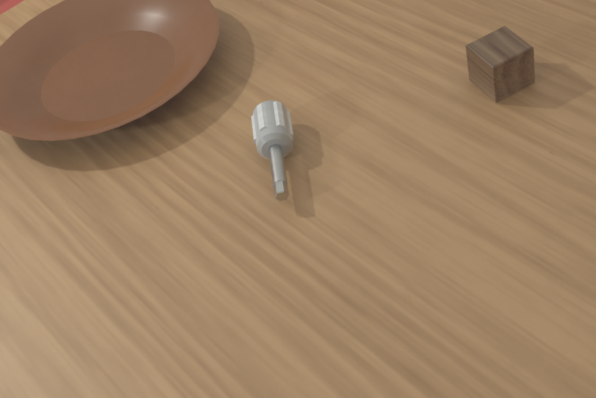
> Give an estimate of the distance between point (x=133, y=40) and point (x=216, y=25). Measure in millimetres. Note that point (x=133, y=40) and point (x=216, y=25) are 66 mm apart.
66
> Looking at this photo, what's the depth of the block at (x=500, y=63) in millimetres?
441
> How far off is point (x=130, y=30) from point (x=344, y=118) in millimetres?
174
